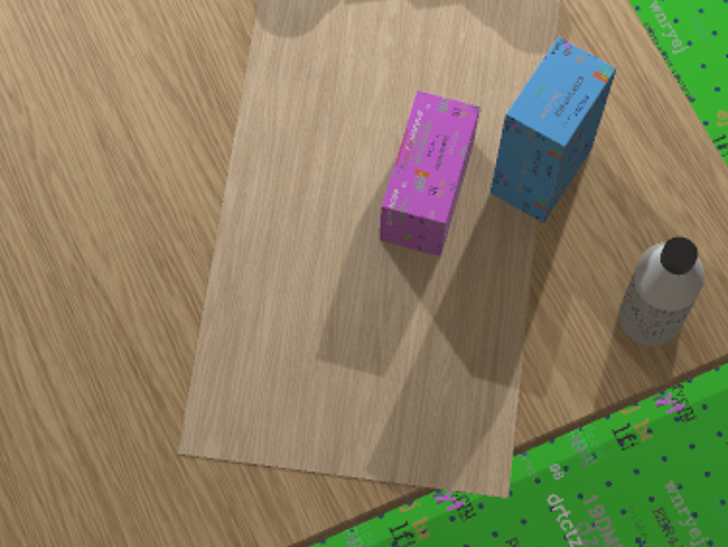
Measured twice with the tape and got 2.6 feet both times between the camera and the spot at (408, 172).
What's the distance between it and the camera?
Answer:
2.6 feet, going by the figure you gave.
